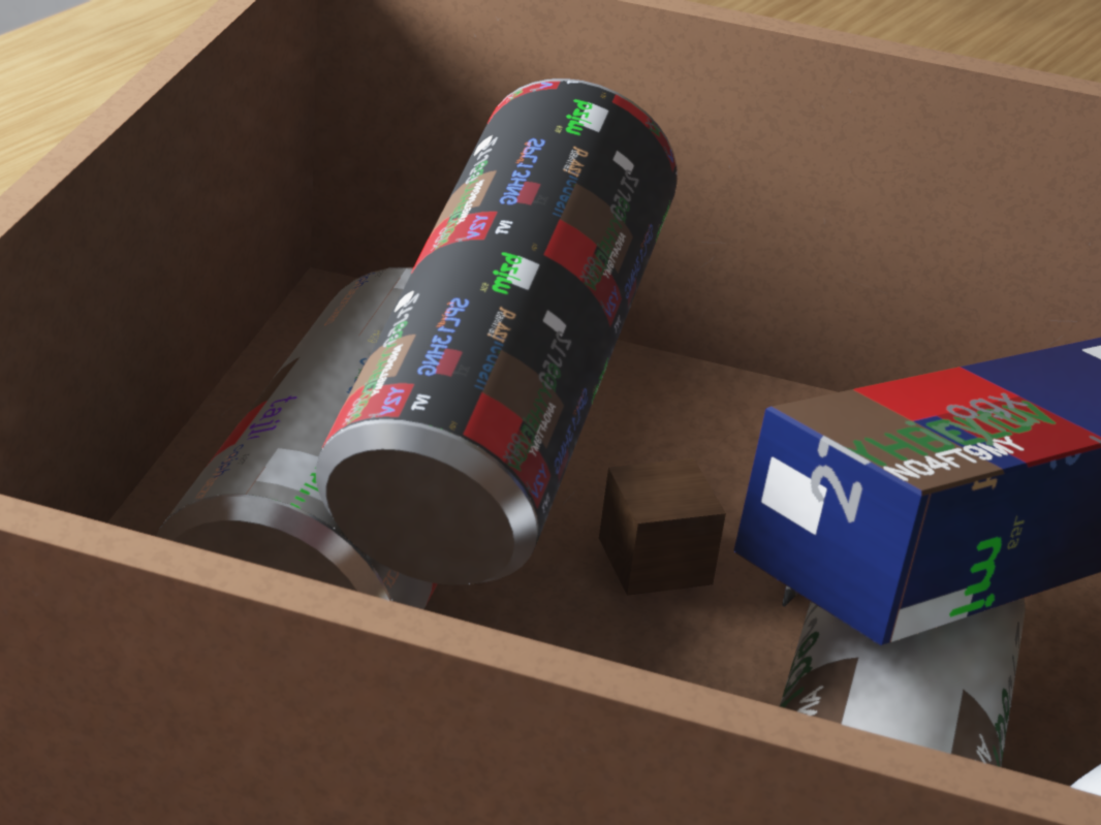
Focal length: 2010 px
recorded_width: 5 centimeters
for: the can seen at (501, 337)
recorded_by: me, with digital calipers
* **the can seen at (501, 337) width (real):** 5 centimeters
